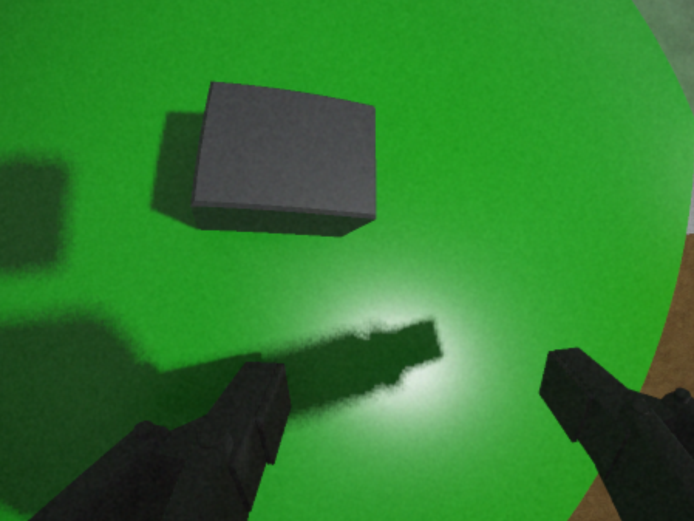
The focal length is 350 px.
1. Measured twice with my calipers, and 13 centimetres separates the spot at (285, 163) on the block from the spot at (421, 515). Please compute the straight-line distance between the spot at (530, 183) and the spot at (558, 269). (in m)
0.043 metres.
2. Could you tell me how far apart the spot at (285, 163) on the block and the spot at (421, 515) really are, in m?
0.13 metres.
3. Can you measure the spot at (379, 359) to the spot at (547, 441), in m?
0.107 metres.
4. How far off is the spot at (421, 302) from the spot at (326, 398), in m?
0.044 metres.
